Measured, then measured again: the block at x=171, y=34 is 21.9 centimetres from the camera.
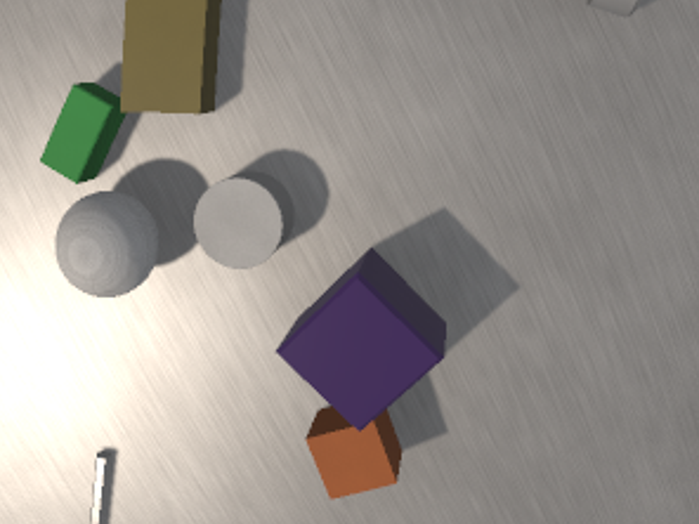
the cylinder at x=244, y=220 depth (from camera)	22.6 centimetres
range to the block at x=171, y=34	21.9 centimetres
